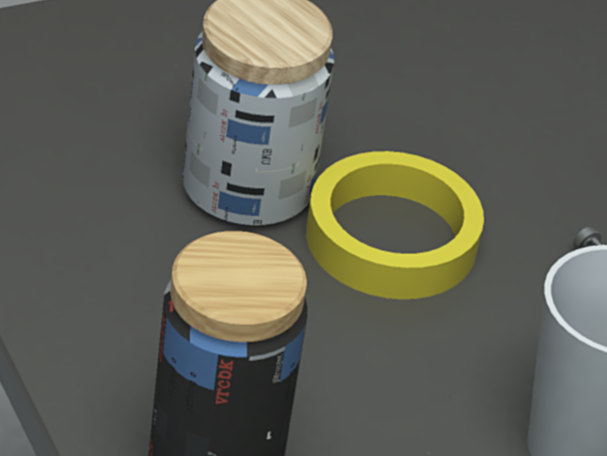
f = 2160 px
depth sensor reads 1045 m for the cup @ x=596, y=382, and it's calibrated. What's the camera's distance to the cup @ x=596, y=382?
Roughly 1045 mm. The 1045 m figure must have the wrong number or unit.
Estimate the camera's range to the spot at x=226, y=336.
972 mm
